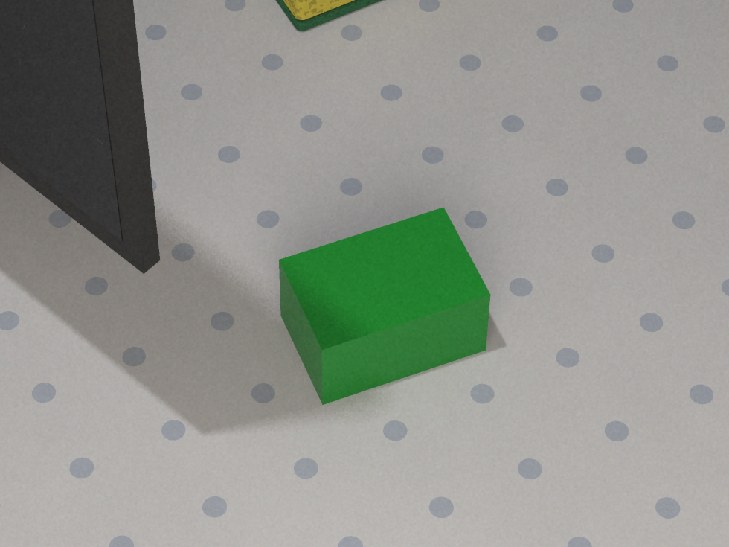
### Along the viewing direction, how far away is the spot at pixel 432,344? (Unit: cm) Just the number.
92

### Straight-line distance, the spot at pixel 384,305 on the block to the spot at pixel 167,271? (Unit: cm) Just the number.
10.4

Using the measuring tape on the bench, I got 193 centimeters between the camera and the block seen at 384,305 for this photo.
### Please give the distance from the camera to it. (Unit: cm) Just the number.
193

